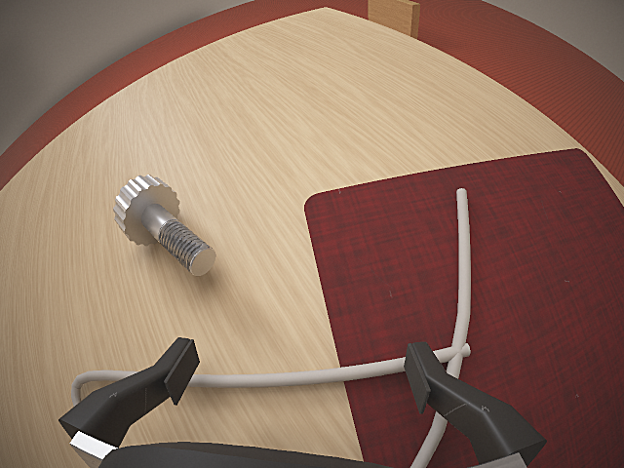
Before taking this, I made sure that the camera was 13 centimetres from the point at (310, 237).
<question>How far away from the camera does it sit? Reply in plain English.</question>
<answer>You said it's 13 centimetres.</answer>
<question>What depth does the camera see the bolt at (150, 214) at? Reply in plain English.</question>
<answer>12 centimetres from the camera.</answer>
